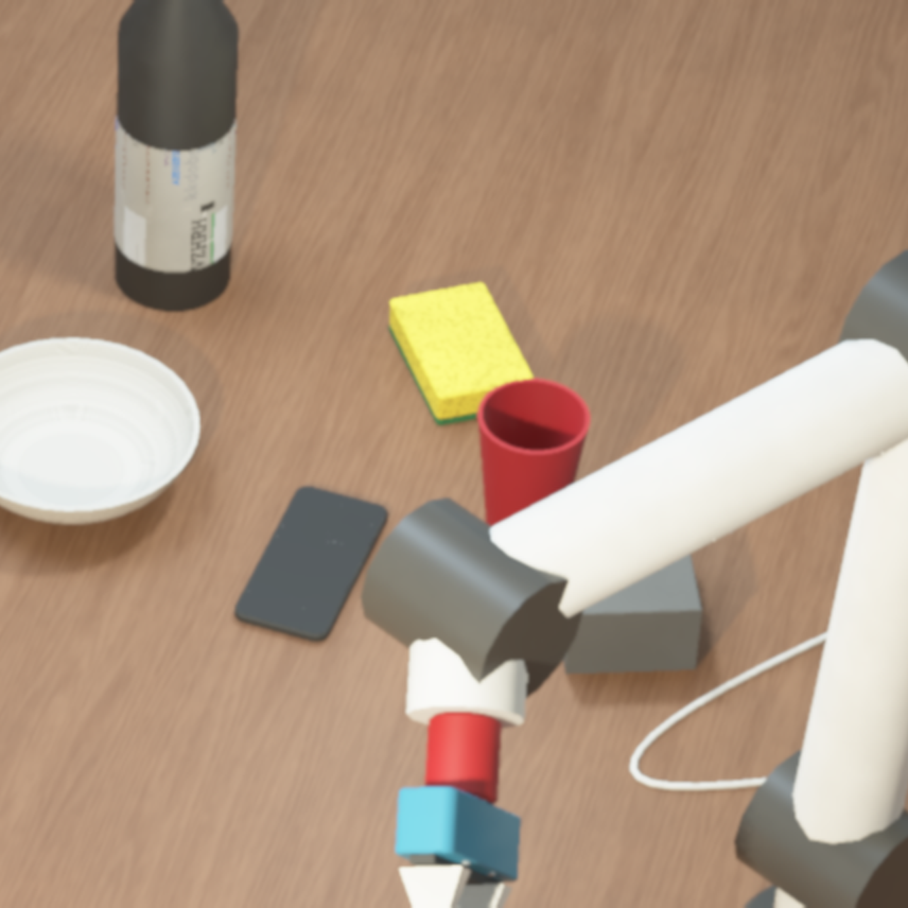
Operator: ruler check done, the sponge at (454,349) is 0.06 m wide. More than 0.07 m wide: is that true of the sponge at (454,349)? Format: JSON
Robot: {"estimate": false}
